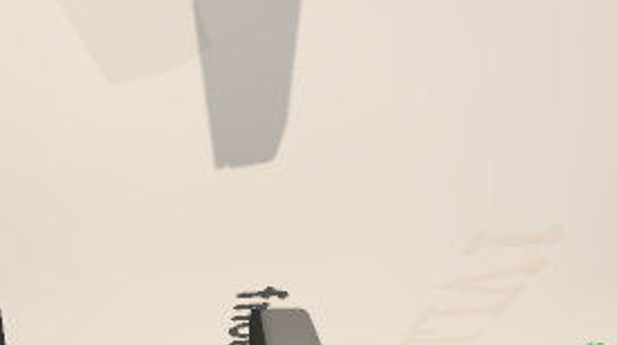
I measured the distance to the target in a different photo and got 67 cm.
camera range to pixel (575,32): 11 cm
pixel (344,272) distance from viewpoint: 15 cm
